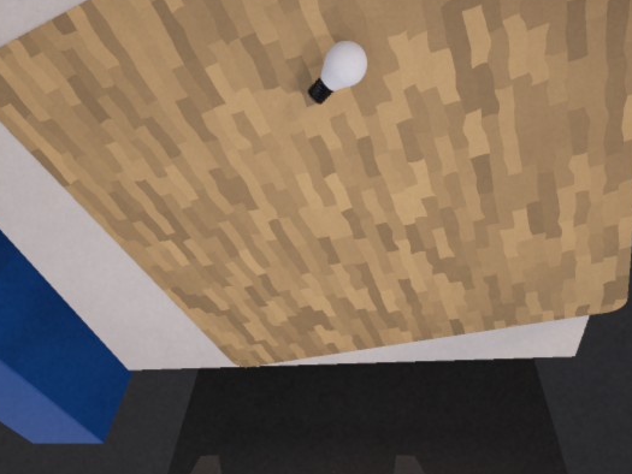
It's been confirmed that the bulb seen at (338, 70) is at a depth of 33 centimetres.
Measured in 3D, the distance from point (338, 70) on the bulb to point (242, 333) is 41 centimetres.
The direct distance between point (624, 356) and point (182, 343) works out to 240.3 centimetres.
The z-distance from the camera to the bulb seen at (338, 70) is 33 centimetres.
